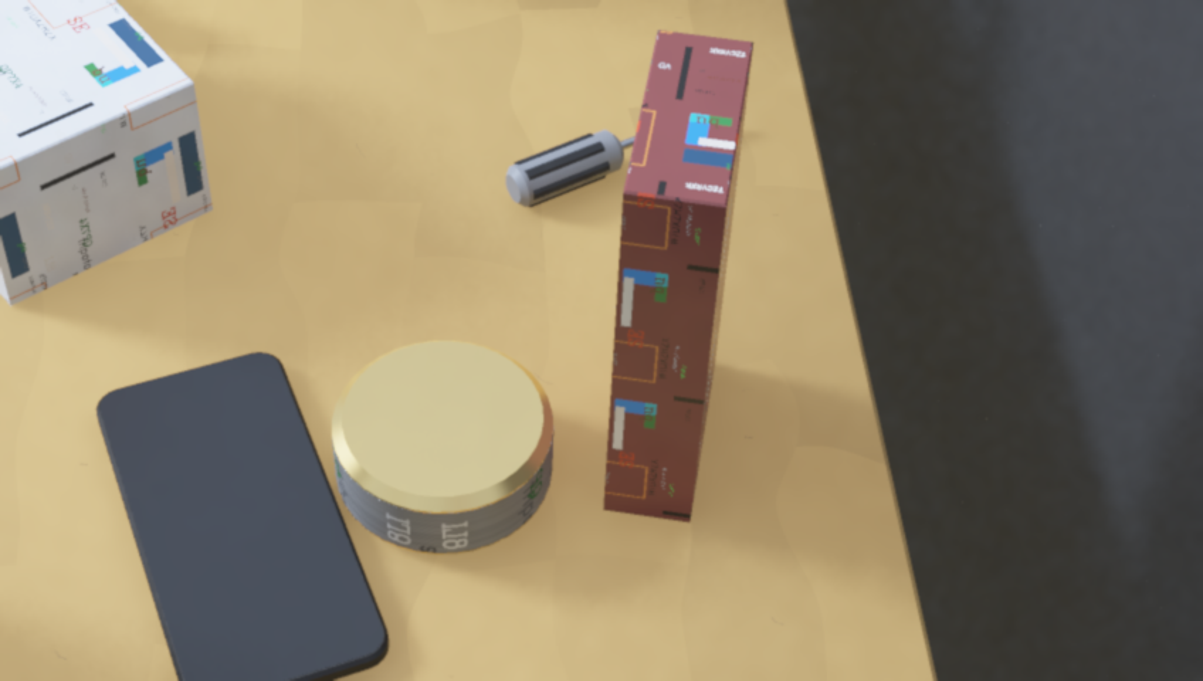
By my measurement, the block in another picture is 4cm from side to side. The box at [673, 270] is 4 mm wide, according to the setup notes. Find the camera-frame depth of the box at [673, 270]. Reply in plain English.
I'd say 69cm.
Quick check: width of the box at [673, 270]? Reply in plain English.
Roughly 4cm. The 4 mm figure must have the wrong number or unit.
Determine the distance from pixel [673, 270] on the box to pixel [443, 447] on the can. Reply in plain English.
They're about 13cm apart.
